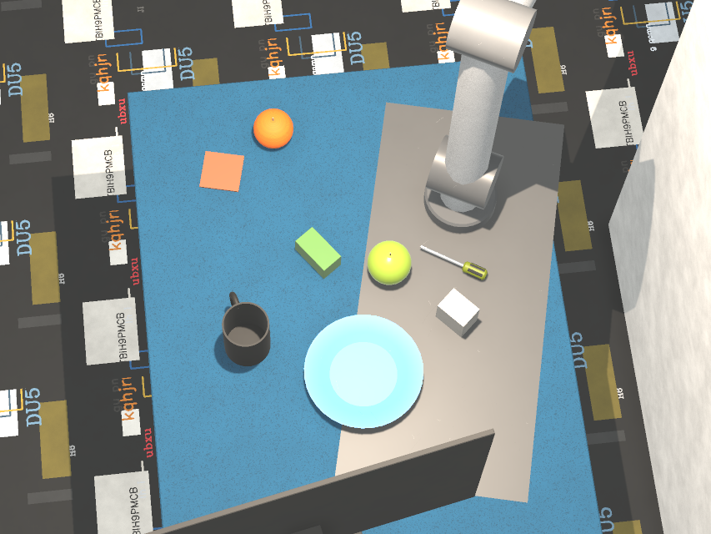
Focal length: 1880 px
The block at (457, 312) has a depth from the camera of 314 cm.
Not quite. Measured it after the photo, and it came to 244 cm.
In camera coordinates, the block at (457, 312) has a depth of 244 cm.
